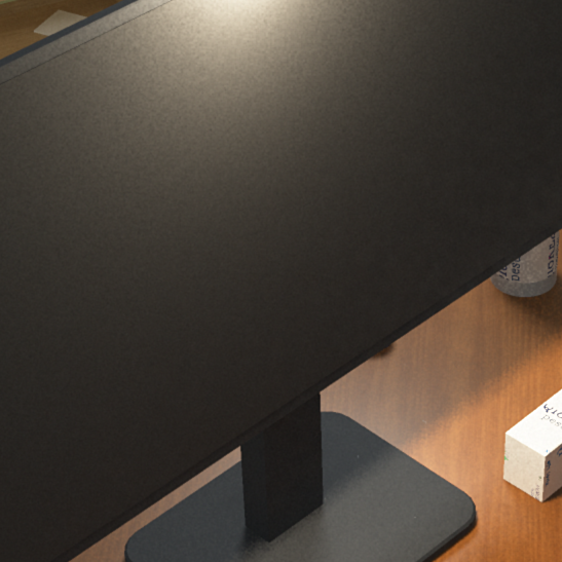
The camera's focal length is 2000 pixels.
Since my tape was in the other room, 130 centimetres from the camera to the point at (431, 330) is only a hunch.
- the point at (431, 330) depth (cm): 163.3
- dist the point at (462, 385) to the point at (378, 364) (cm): 7.2
